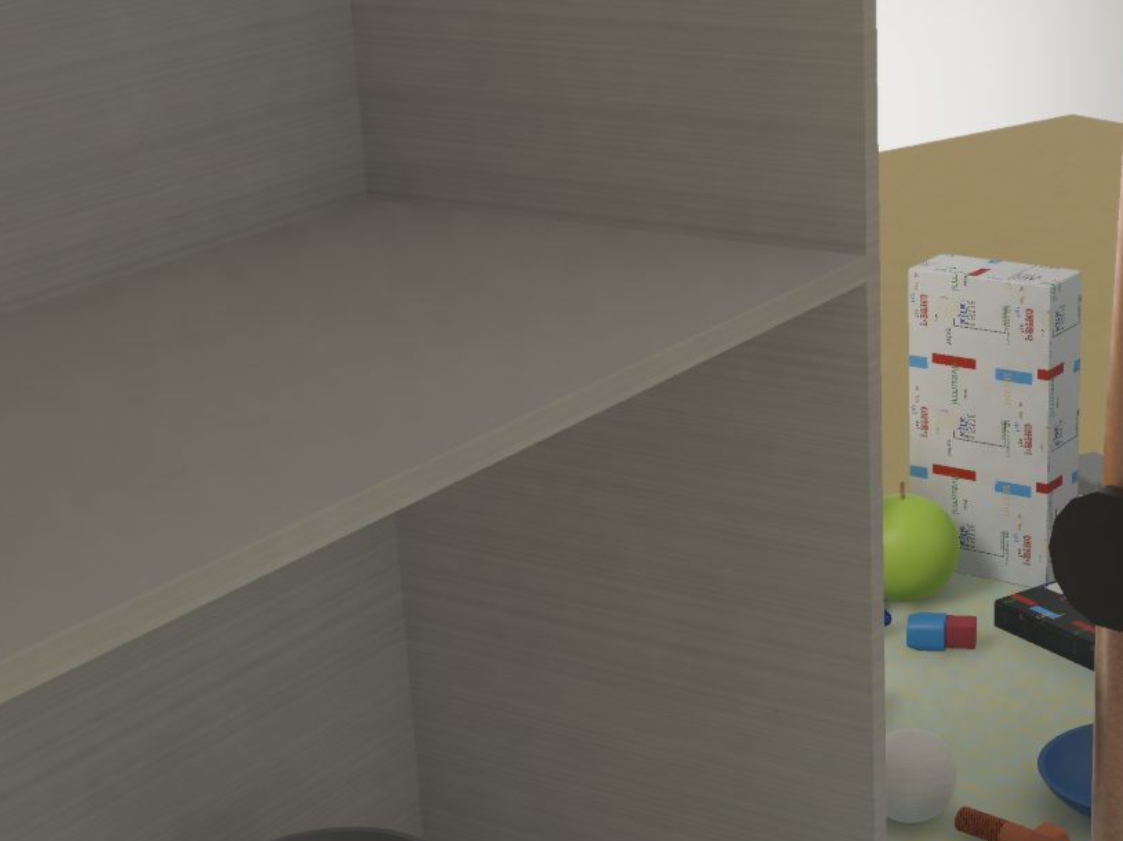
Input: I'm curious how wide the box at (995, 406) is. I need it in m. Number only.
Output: 0.1
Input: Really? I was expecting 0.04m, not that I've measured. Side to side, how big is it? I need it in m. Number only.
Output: 0.1
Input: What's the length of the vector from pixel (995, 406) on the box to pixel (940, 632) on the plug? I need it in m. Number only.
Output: 0.14
